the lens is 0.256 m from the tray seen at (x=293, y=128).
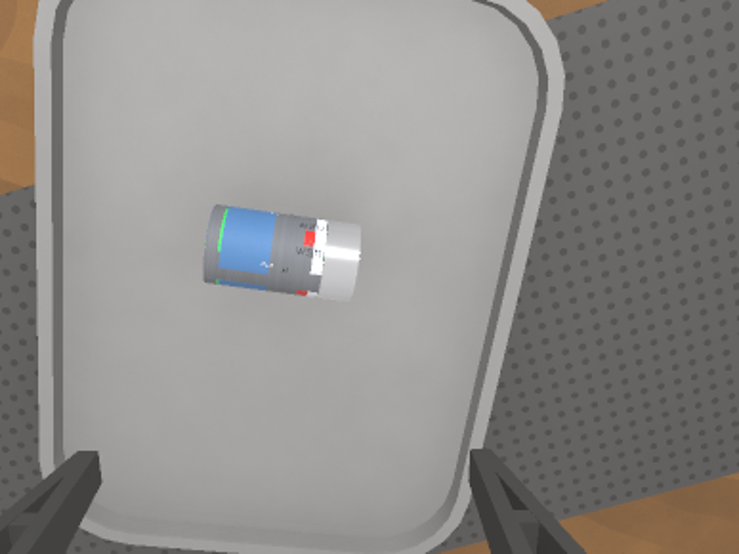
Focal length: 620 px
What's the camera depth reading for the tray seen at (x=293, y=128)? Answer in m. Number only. 0.256
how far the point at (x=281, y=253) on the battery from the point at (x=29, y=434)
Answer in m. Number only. 0.169
